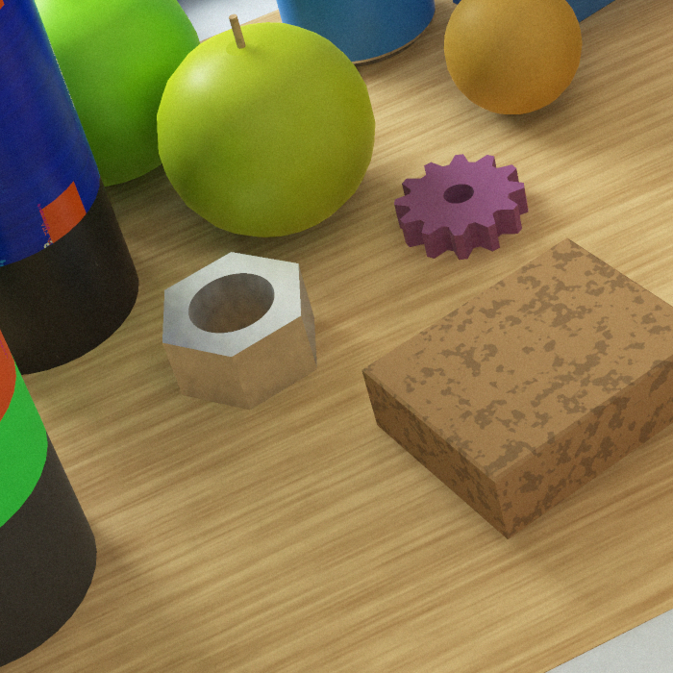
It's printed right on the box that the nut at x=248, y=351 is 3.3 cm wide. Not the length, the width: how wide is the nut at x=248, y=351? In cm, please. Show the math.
Real size ≈ 3.3 cm (your figure)
No estimate is needed, so the answer is 3.3 cm.
